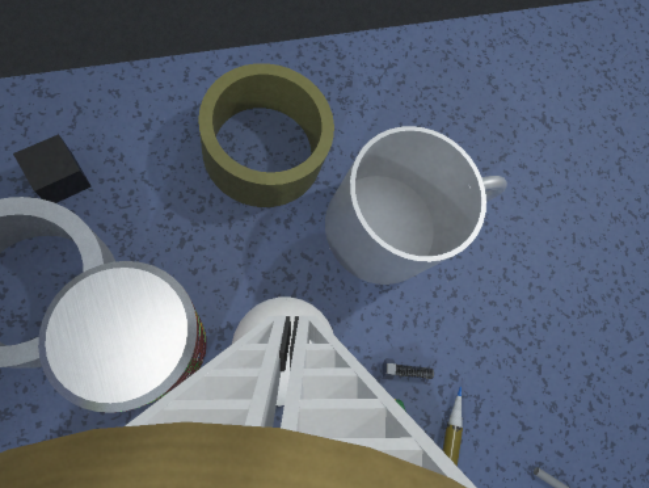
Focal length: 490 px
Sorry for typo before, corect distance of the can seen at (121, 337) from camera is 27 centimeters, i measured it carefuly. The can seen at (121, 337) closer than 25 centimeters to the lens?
No

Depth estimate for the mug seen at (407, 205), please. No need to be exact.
48 centimeters

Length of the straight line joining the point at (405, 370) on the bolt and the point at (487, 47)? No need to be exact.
38 centimeters

